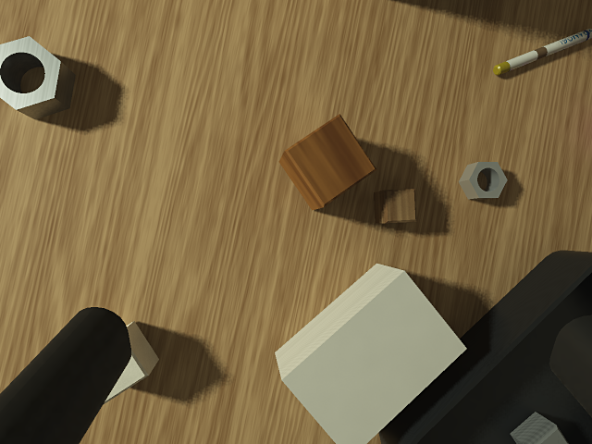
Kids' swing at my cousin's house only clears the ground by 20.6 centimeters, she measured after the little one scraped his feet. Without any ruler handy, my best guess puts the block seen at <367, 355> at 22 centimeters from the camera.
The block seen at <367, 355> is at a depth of 21.9 centimeters.
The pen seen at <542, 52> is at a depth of 28.2 centimeters.
